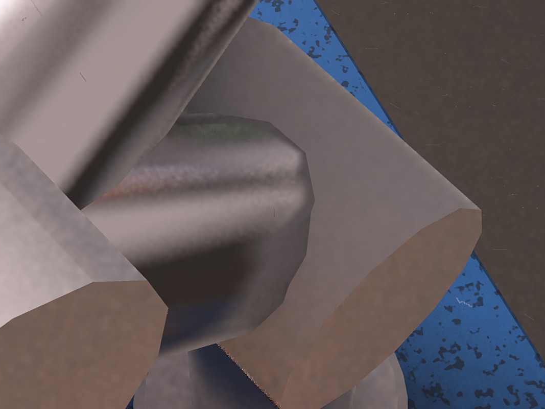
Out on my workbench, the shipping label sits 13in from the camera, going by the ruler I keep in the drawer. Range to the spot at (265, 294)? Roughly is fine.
Roughly 13in.
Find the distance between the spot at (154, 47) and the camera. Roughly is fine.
Roughly 11in.
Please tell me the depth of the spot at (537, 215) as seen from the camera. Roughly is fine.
Roughly 63in.
